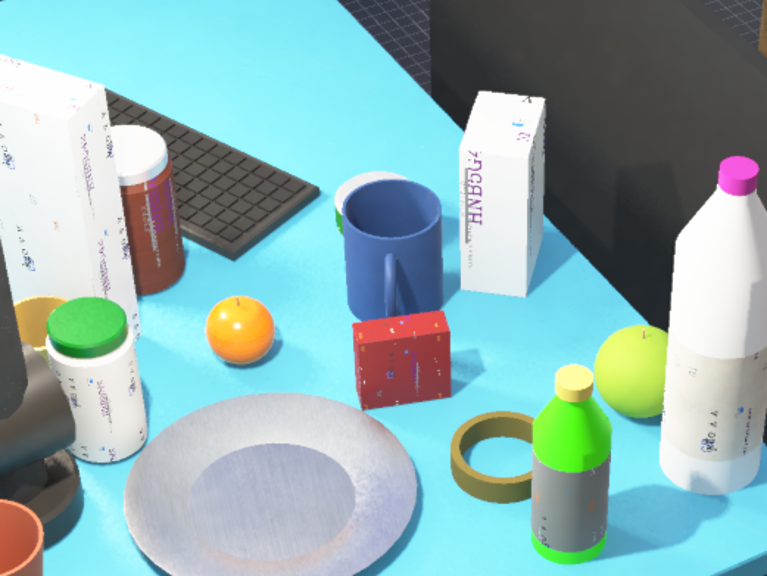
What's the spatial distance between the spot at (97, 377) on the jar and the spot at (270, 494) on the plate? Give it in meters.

The segment joining the spot at (97, 377) on the jar and the spot at (270, 494) on the plate has a length of 0.17 meters.

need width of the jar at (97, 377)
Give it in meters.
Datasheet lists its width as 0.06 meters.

The physical width of the jar at (97, 377) comes out to 0.06 meters.

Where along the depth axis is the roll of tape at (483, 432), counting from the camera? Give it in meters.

The camera is separated from the roll of tape at (483, 432) by 1.81 meters.

